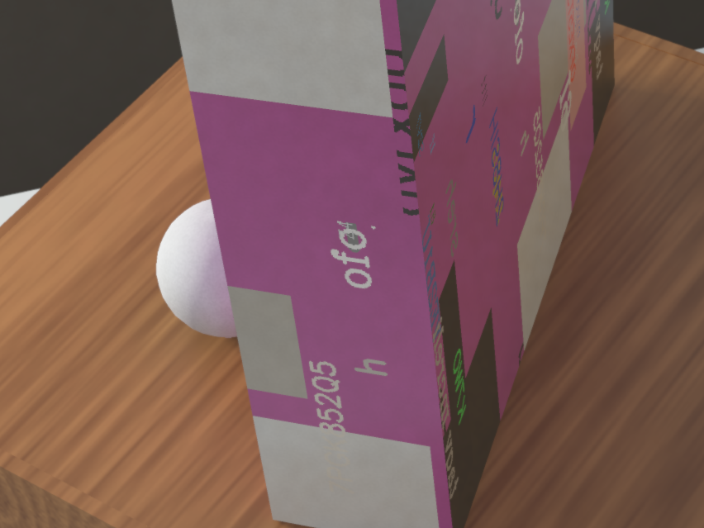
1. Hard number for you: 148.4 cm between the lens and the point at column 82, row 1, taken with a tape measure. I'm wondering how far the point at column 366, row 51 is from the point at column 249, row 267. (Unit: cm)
9.2
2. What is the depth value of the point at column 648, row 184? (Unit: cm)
78.7
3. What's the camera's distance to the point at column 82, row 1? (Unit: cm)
148.4
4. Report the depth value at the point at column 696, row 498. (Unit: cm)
68.8
